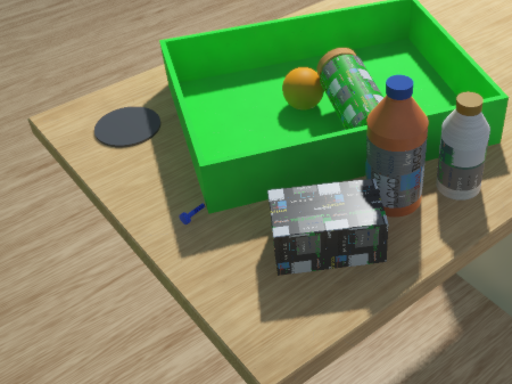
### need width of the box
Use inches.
The physical width of the box comes out to 4.9 inches.

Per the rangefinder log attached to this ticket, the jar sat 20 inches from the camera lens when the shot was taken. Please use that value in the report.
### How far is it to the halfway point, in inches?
That comes to 10 inches.

